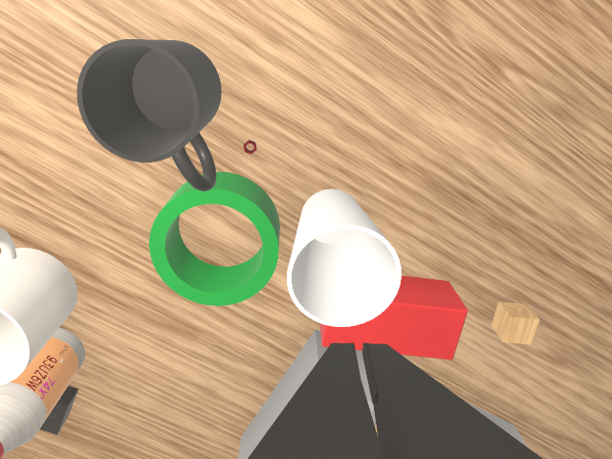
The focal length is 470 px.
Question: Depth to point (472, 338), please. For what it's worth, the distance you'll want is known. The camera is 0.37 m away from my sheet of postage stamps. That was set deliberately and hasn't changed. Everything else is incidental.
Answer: 0.459 m.

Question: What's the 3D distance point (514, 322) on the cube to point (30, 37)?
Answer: 0.46 m.

